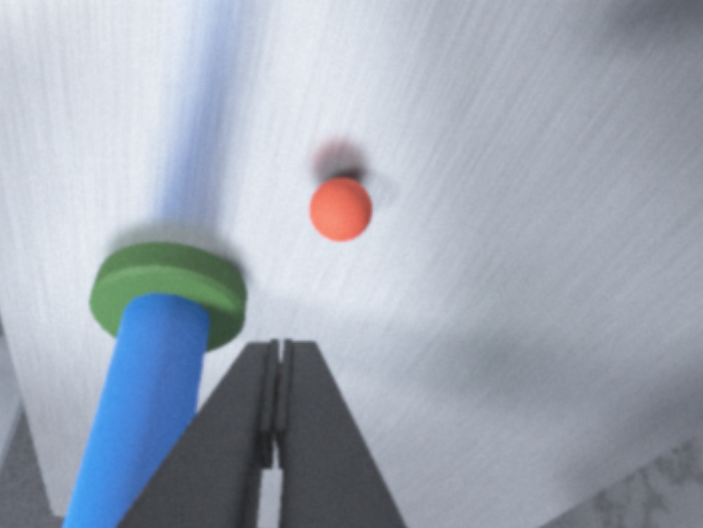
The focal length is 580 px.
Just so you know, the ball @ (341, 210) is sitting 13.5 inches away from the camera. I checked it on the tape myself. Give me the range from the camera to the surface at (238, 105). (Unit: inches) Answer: 12.8 inches.
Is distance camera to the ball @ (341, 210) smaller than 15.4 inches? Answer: Yes.
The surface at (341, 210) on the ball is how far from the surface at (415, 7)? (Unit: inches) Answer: 4.7 inches.
